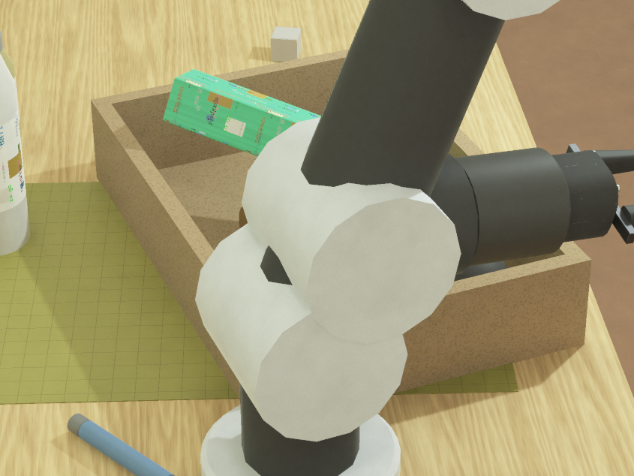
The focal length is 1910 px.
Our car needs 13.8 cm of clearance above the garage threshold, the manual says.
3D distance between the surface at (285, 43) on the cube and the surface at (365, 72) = 69.1 cm.
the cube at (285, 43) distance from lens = 180.1 cm.
